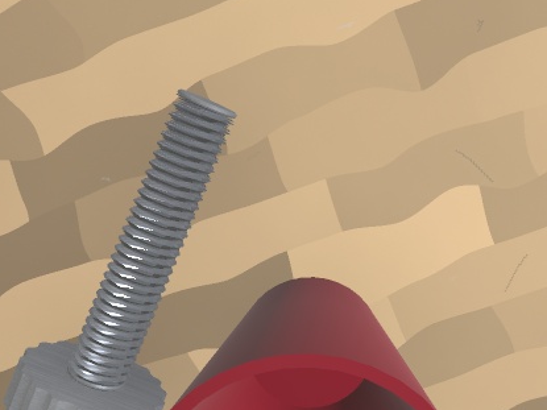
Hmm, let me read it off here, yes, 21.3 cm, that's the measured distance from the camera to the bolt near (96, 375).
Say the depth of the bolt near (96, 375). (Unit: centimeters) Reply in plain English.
The camera is separated from the bolt near (96, 375) by 21.3 cm.
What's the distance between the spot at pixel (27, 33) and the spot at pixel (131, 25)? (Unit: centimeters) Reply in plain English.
The Euclidean distance from the spot at pixel (27, 33) to the spot at pixel (131, 25) measures 3.1 cm.
